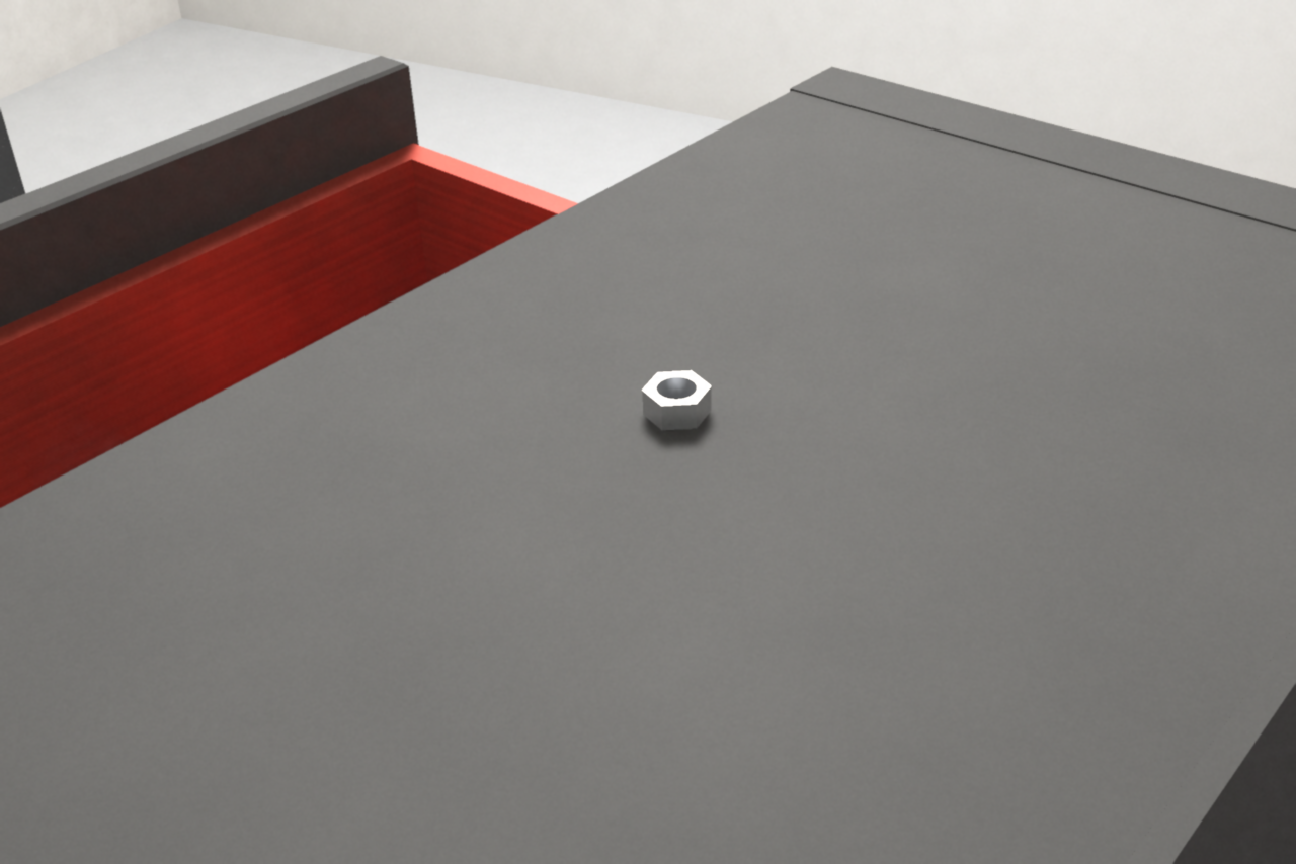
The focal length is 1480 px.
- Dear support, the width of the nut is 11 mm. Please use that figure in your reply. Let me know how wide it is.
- 11 mm
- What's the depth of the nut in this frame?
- 242 mm
